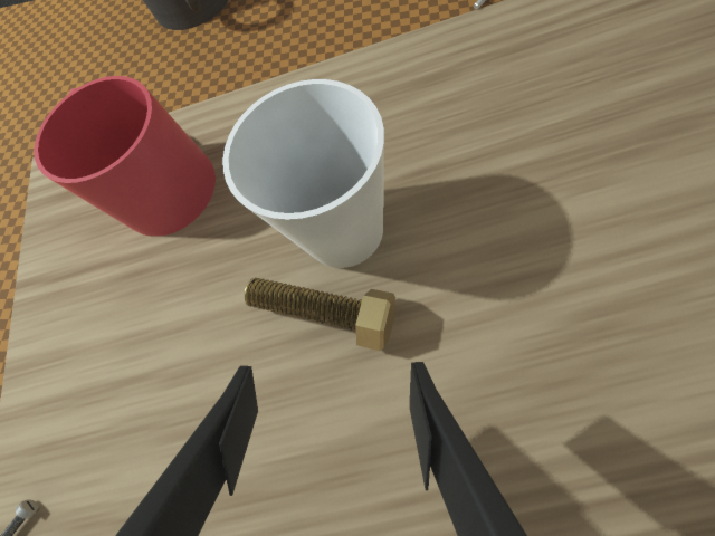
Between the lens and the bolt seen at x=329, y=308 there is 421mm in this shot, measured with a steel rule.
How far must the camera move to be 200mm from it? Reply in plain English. It works out to 221mm.
